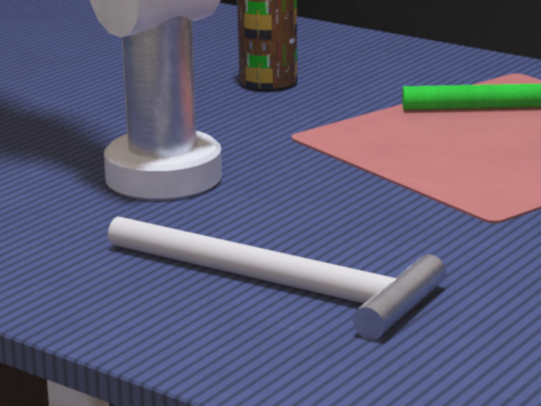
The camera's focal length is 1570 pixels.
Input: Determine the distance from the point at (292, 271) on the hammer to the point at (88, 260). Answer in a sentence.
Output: The segment joining the point at (292, 271) on the hammer and the point at (88, 260) has a length of 0.19 m.
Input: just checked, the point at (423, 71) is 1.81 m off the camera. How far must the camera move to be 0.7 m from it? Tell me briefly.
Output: That comes to 1.11 m.
